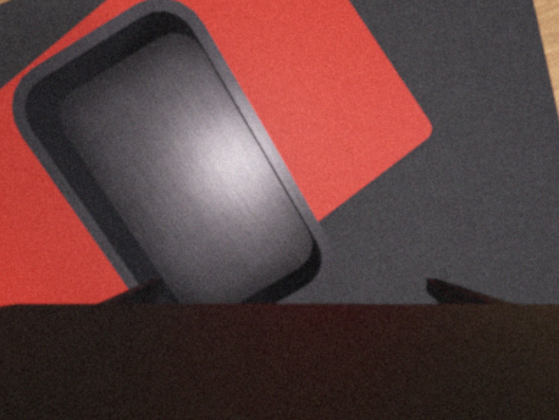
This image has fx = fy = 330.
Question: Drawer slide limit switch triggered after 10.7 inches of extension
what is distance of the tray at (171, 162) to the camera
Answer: 9.8 inches.

